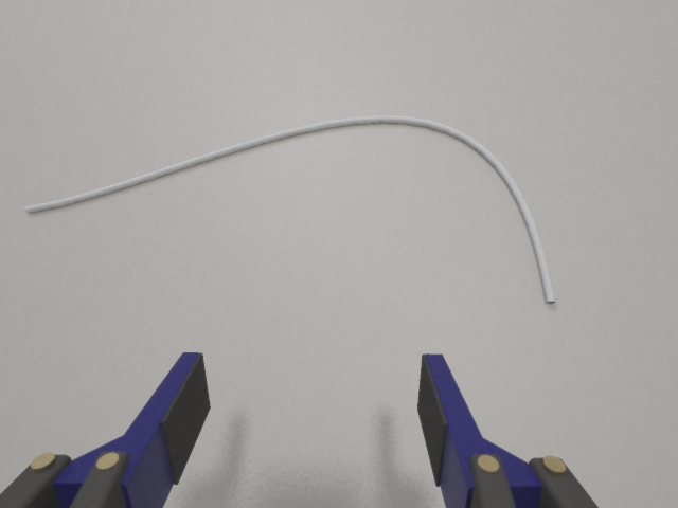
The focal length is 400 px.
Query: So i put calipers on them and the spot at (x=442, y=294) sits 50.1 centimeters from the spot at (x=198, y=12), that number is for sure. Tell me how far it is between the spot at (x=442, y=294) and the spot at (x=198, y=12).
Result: 50.1 centimeters
